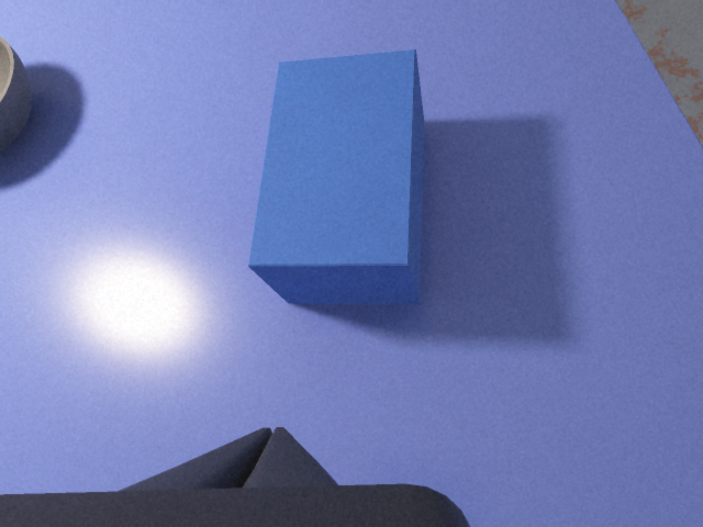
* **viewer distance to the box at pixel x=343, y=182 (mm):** 259
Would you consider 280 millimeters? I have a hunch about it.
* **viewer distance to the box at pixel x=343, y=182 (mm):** 259
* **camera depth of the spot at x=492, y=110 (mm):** 333
